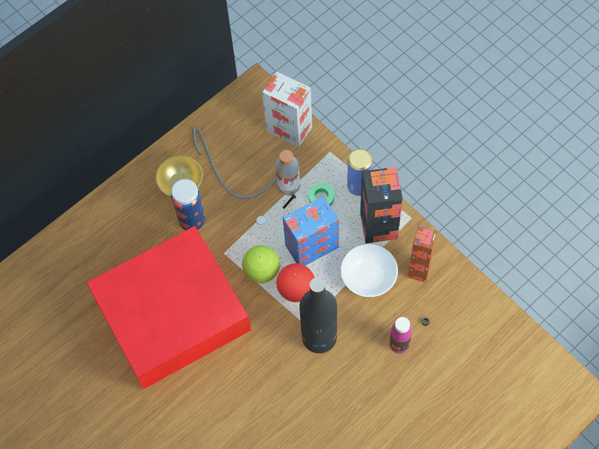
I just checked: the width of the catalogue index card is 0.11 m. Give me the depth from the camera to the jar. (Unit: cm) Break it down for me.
Actual span ≈ 5.8 cm
Edges: (174, 208), (201, 201)
Apparent span = √((201 − 174)² + (208 − 201)²) = 28 px
Focal length ≈ 1150 px
Distance from the camera = focal length × actual span / apparent span = 1150 × 5.8 / 28 = 238.2 cm
